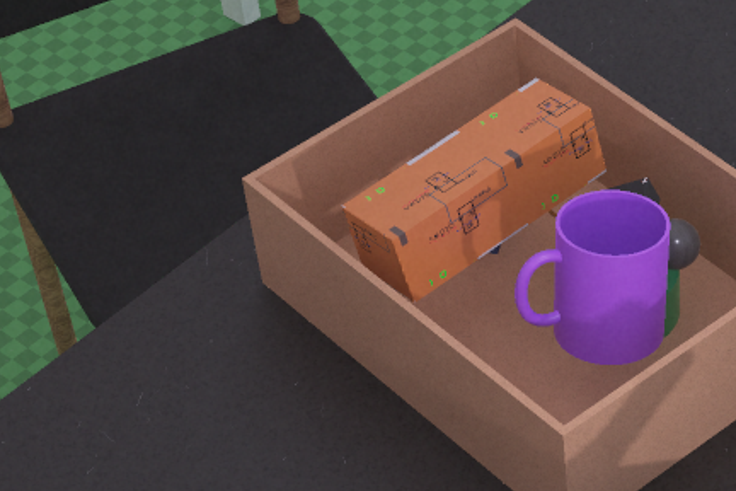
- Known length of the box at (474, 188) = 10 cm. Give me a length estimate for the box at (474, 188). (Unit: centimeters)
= 10
